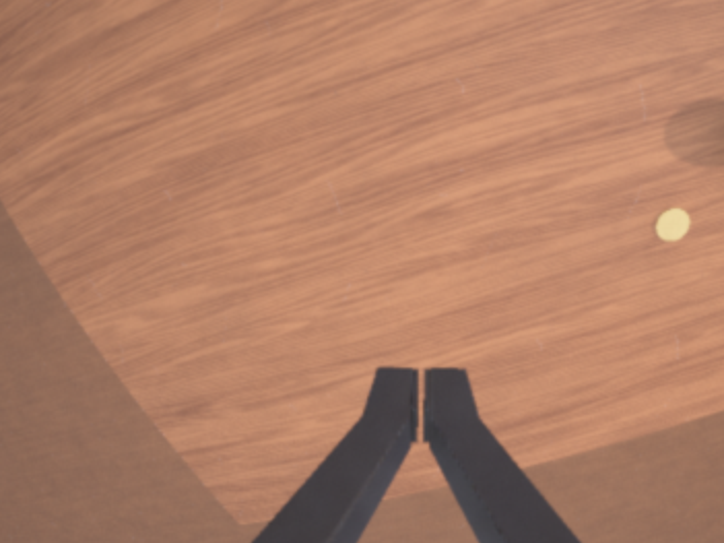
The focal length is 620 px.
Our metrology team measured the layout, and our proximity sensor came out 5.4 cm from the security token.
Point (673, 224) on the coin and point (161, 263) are 30.7 cm apart.
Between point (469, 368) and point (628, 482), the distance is 152.5 cm.
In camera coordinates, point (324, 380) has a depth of 40.6 cm.
